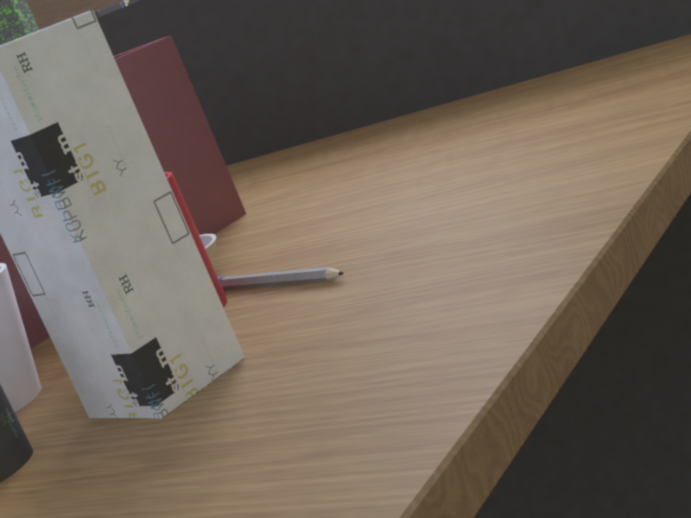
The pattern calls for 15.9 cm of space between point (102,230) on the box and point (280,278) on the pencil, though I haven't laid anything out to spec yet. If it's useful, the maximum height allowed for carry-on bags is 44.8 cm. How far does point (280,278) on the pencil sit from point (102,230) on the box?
19.1 cm
